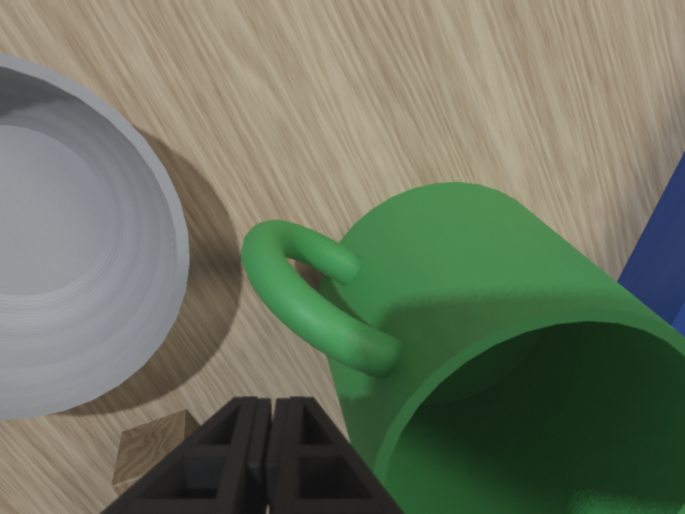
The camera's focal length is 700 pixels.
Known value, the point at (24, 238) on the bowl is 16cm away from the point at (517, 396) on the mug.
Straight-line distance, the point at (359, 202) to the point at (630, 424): 10cm.
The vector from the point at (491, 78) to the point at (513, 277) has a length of 8cm.
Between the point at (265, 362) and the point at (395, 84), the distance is 10cm.
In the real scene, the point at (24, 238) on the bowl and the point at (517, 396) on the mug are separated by 16cm, point to point.
